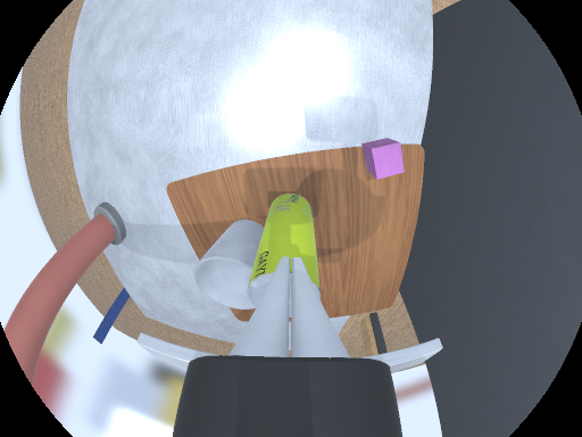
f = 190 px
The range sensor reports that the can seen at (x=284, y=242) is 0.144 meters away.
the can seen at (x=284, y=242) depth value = 0.144 meters
